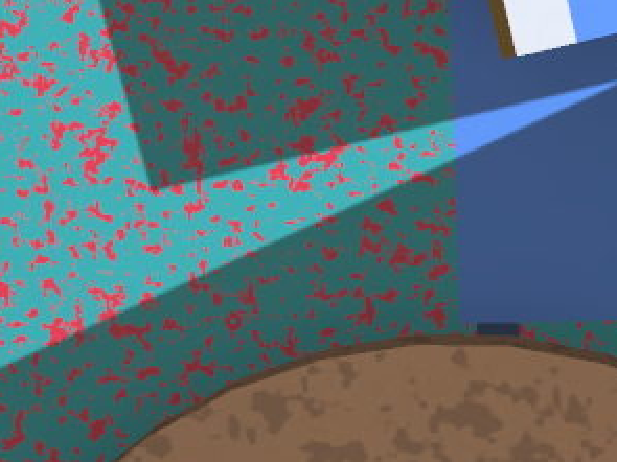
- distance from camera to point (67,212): 0.136 m
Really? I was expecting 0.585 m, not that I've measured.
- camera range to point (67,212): 0.136 m
